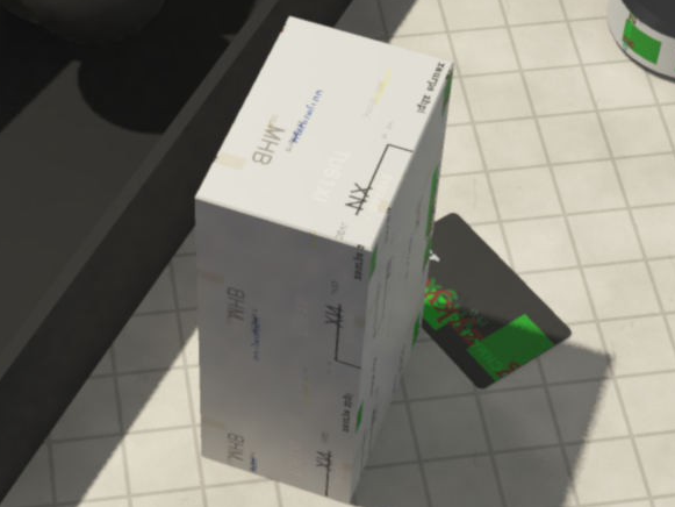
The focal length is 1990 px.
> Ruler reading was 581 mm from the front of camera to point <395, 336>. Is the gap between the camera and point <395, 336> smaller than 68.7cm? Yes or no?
Yes
